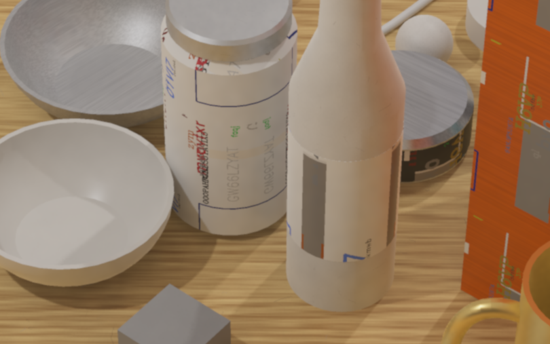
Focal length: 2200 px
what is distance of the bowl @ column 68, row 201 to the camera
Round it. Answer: 1.26 m or so.
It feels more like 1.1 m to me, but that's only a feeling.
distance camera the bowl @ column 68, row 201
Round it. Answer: About 1.26 m from the camera.
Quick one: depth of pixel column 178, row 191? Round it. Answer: 1.23 m or so.
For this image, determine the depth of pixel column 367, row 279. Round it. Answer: It's roughly 1.19 m from the lens.
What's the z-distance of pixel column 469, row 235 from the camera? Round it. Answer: 1.18 m or so.
